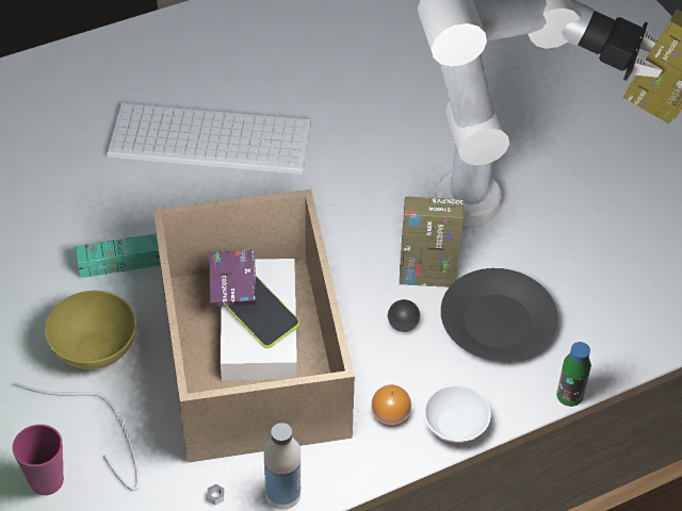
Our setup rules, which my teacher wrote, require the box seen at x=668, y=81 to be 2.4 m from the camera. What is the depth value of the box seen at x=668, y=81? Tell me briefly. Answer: About 2.48 m from the camera.
